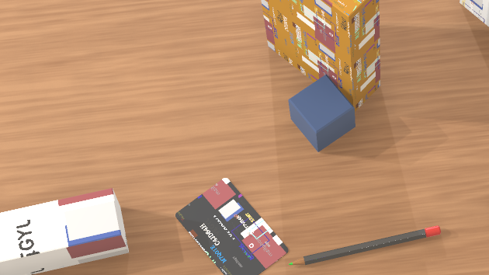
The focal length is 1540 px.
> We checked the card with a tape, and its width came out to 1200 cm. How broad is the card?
About 5.4 cm, going by the photo. Is 1200 cm a typo?
